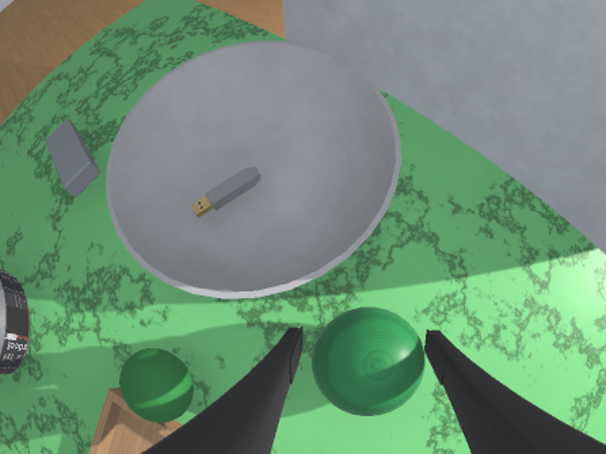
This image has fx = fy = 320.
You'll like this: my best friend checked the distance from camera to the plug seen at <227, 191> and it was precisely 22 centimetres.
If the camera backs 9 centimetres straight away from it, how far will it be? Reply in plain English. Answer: Going by the figure you gave, it's 31 centimetres.
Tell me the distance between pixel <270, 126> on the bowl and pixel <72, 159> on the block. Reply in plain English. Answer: I get 19 centimetres.
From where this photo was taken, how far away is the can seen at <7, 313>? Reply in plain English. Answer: 18 centimetres from the camera.
